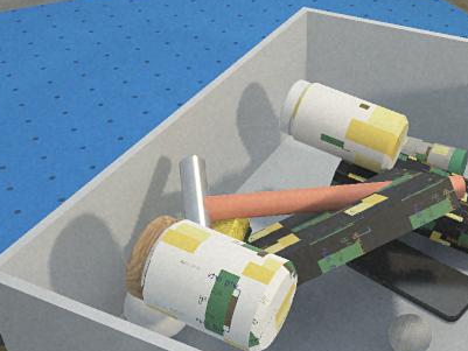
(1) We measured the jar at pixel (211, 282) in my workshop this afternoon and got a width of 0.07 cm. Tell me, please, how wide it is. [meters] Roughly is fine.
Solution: Roughly 0.07 m. The 0.07 cm figure must have the wrong number or unit.
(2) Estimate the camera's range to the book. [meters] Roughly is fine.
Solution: Around 0.63 m.
